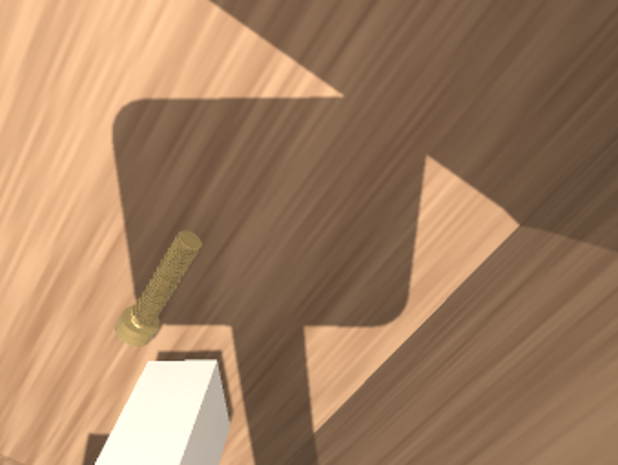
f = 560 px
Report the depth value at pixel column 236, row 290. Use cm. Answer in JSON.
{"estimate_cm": 12}
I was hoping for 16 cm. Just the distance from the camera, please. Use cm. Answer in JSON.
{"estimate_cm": 12}
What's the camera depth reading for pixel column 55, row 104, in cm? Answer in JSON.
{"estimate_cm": 10}
